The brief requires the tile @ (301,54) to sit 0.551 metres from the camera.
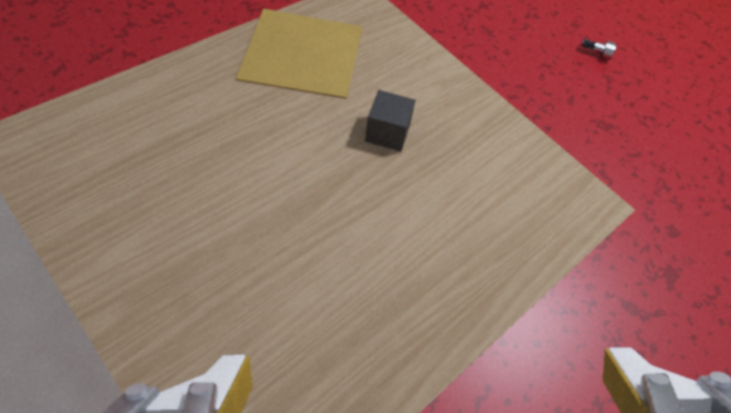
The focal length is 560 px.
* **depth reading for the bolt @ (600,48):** 0.555 metres
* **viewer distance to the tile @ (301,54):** 0.526 metres
